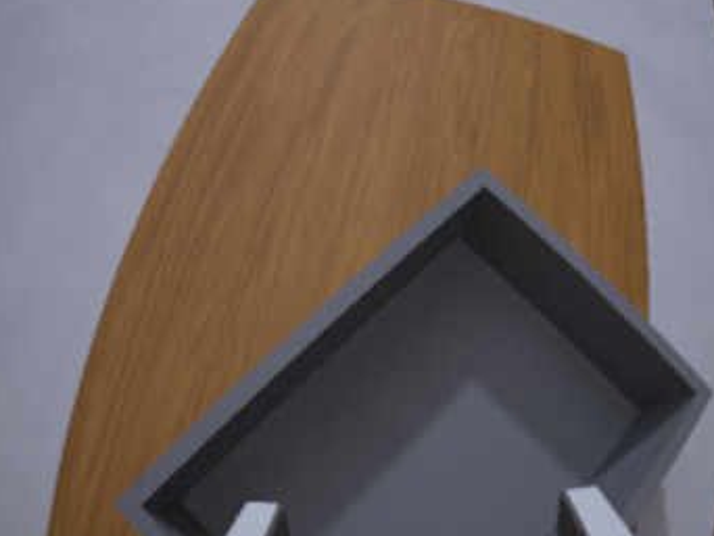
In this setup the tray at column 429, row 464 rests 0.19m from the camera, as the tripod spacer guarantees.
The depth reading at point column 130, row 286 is 0.218m.
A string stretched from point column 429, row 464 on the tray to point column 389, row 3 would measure 0.289m.
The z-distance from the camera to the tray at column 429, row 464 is 0.19m.
